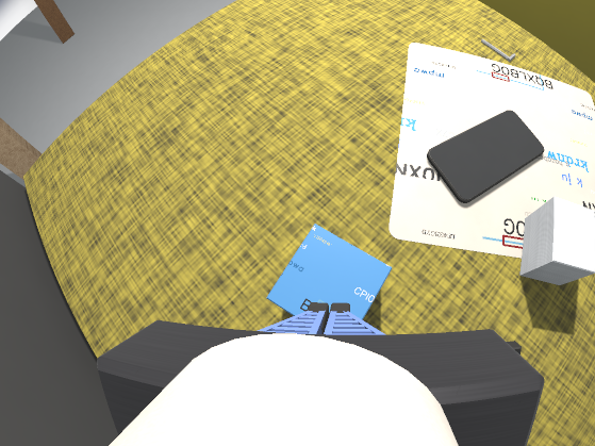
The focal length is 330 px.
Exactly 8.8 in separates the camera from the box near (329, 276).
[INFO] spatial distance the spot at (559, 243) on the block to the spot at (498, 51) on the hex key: 12.2 in.
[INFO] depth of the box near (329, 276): 8.8 in.
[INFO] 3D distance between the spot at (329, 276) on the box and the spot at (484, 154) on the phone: 8.8 in.
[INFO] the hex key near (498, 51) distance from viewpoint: 14.4 in.
